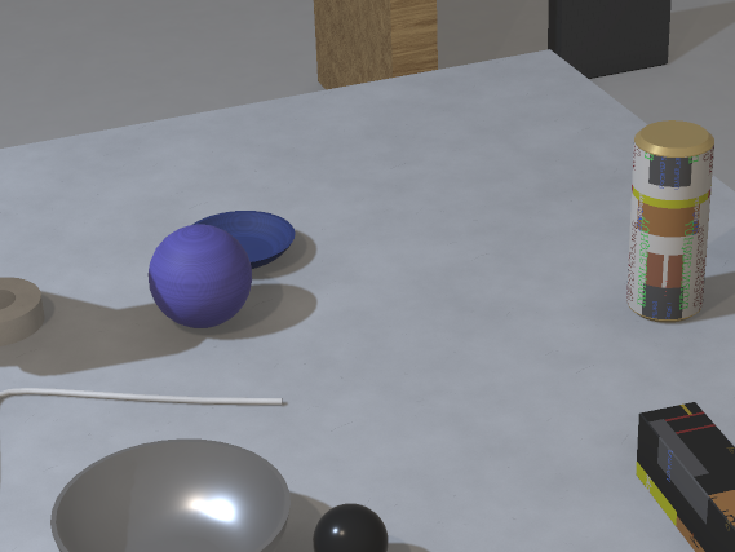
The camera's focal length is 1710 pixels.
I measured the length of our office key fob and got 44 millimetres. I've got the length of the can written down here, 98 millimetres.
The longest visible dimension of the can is 98 millimetres.
